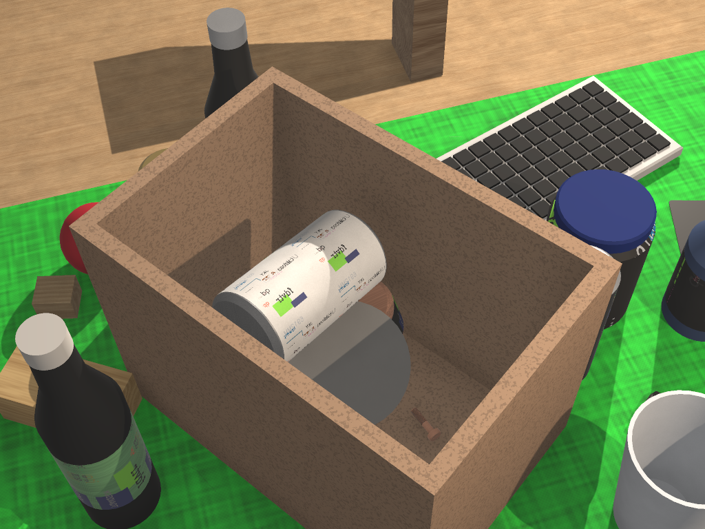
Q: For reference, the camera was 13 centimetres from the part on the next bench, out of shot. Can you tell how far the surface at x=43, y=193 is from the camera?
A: 214.5 centimetres
